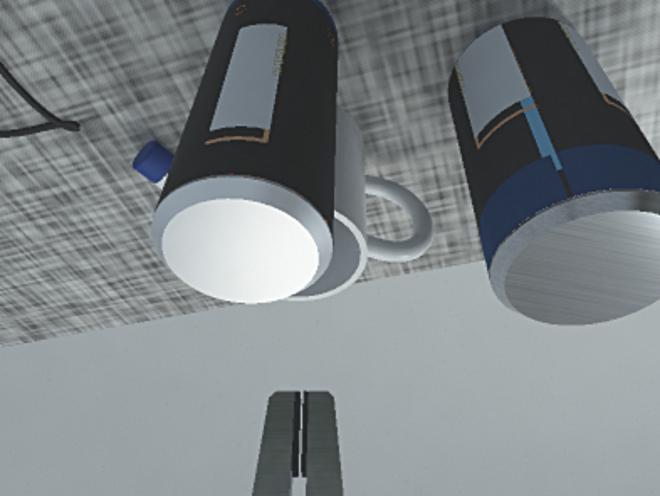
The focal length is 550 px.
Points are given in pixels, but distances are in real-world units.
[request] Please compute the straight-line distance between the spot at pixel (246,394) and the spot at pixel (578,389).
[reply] 1.237 m
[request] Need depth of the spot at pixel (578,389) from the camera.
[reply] 2.045 m
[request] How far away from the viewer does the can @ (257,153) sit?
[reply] 0.151 m
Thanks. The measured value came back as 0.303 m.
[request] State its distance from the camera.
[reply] 0.303 m
